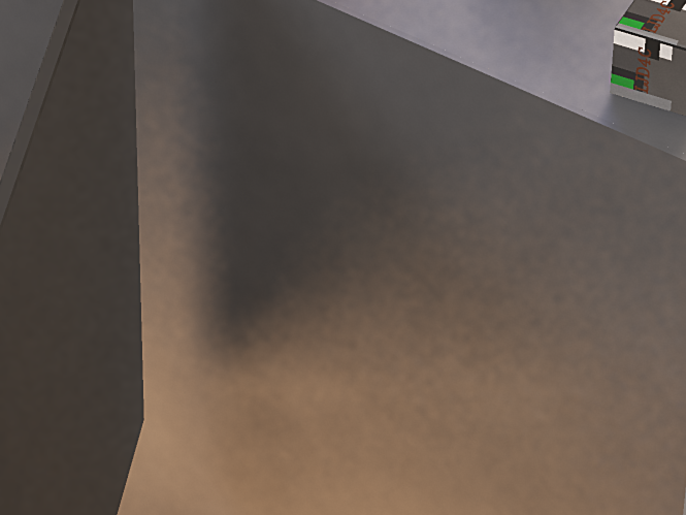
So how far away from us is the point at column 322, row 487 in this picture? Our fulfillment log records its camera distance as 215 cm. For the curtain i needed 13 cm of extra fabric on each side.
215 cm

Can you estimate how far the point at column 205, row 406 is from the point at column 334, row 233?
~19 cm

